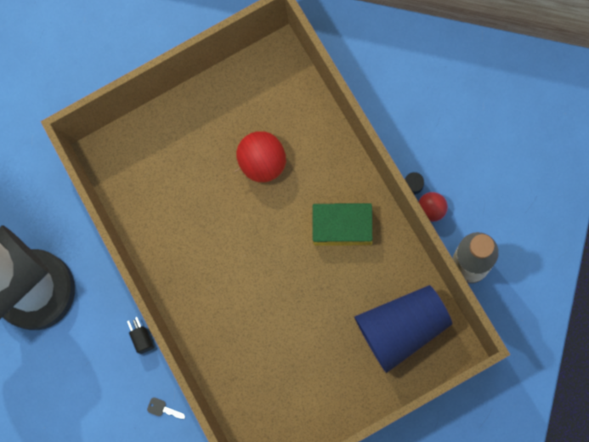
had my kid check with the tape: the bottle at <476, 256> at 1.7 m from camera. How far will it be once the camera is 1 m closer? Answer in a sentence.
That would be 0.7 m.

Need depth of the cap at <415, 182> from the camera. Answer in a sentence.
The depth is 1.89 m.

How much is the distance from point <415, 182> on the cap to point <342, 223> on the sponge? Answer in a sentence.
It comes to 0.14 m.

